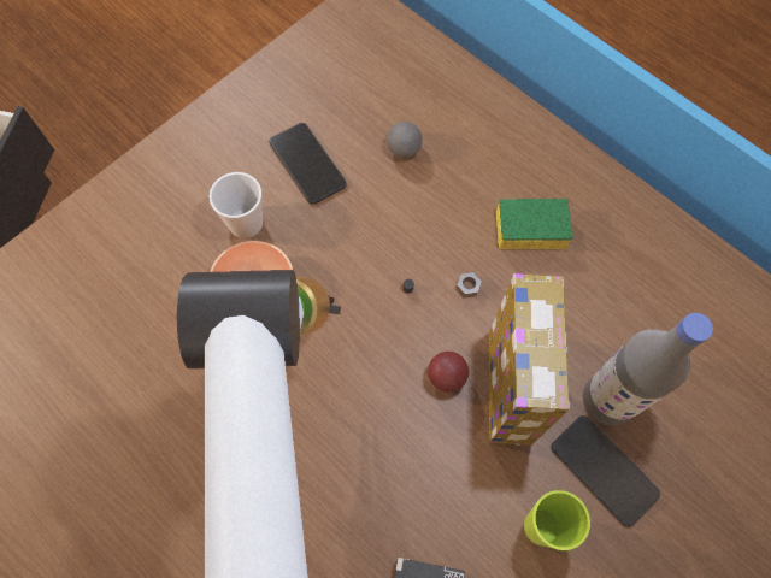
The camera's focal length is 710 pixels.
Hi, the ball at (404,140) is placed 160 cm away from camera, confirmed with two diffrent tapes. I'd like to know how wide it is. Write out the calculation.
Distance from the camera = 160.0 cm (given)
Endpoints: (387, 139), (422, 139)
Span in pixels = 422 - 387 = 35 px
Real span = distance from the camera × span in pixels / focal length = 160.0 × 35 / 710 = 7.9 cm
